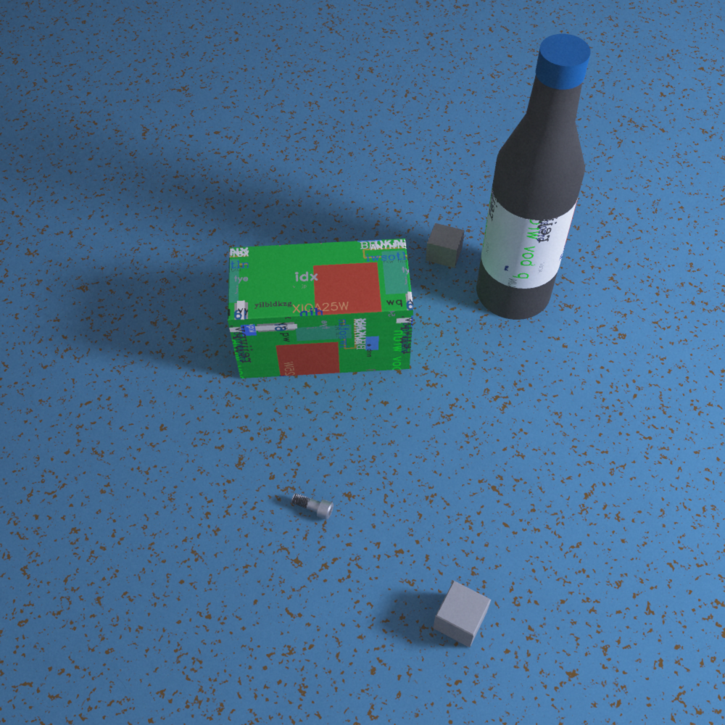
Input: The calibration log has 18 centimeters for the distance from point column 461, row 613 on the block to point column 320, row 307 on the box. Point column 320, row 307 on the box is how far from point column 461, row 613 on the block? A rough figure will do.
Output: 18 centimeters
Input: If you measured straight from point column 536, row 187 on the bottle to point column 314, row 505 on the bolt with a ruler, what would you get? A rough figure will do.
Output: 21 centimeters
